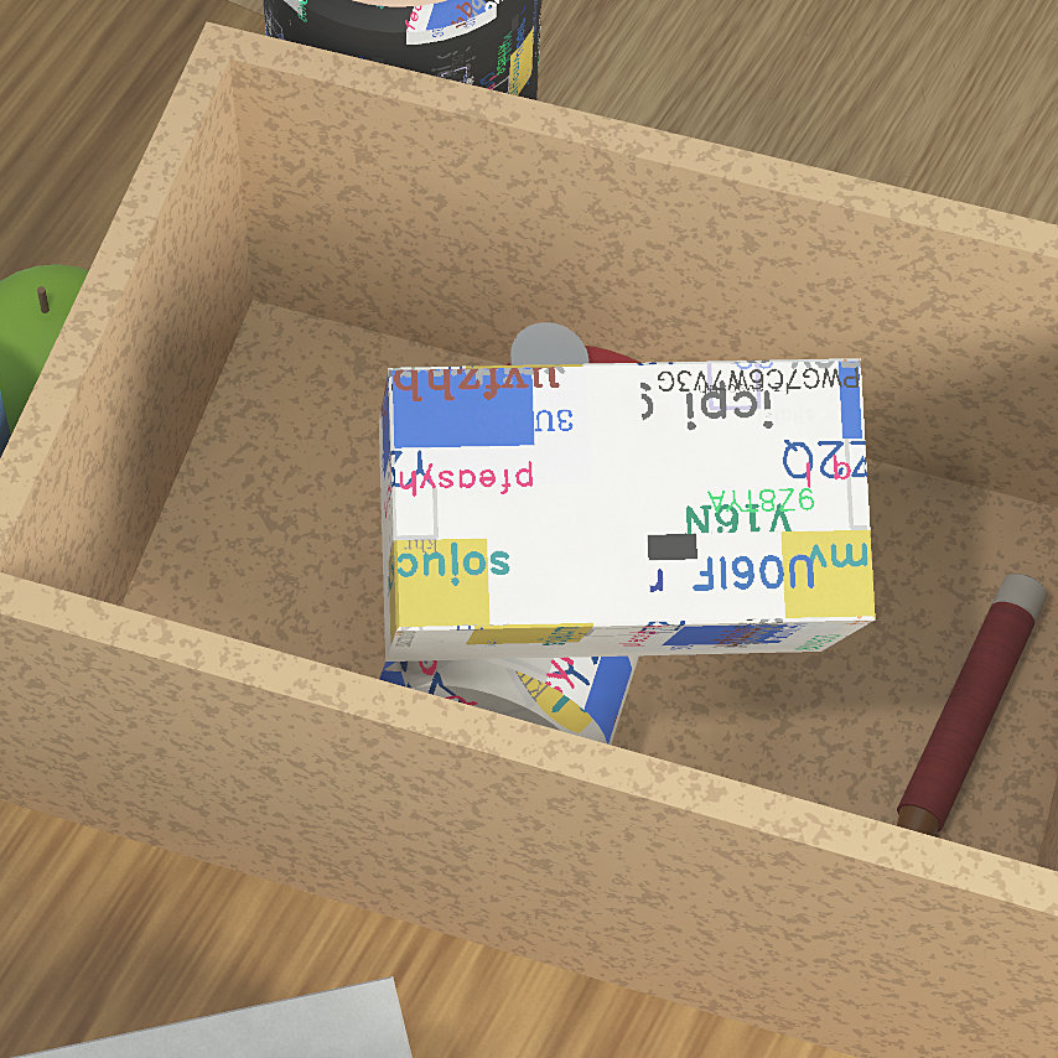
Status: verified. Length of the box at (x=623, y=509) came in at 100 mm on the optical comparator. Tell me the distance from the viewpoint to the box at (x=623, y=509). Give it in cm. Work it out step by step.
Physical size = 10.0 cm (your figure)
Edge pixels: (382, 514), (867, 503)
Size in pixels = sqrt((867 - 382)**2 + (514 - 503)**2) = 485 px
Focal length ~ 2720 px
Depth = focal length * physical size / size in pixels = 2720 * 10.0 / 485 = 56.1 cm
